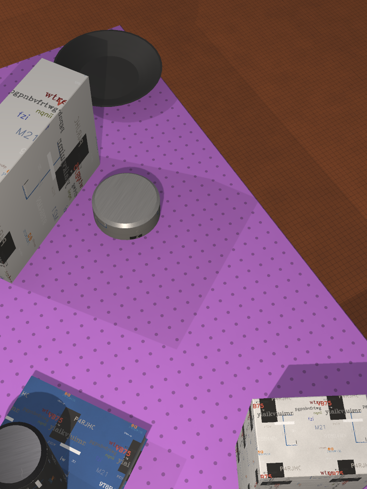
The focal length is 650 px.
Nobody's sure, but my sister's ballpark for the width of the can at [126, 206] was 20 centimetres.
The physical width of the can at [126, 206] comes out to 8.3 centimetres.
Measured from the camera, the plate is 97.3 centimetres away.
